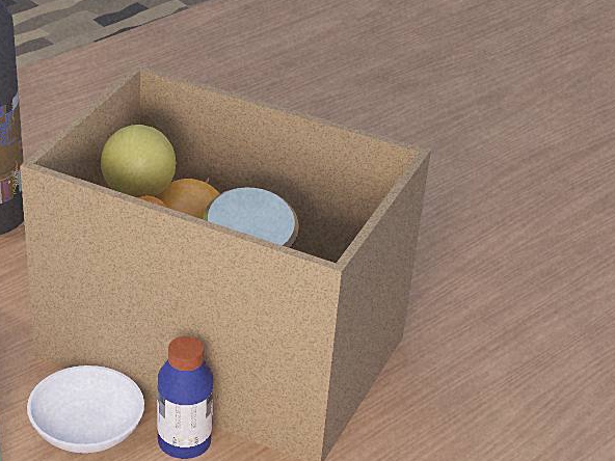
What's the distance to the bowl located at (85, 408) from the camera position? 1234 mm.
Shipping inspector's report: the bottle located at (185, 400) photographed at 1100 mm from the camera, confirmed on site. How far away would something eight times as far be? 8800 mm.
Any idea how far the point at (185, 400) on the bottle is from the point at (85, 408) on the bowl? 121 mm.
